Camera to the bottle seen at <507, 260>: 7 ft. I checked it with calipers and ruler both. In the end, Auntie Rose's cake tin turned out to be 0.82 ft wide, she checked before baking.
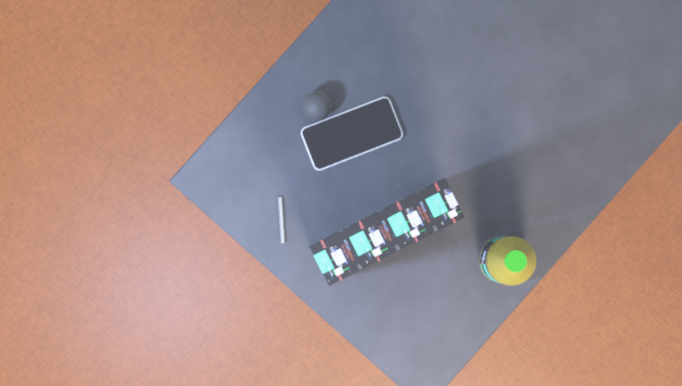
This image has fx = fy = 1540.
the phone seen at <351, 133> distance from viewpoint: 7.5 ft
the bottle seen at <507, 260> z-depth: 7 ft
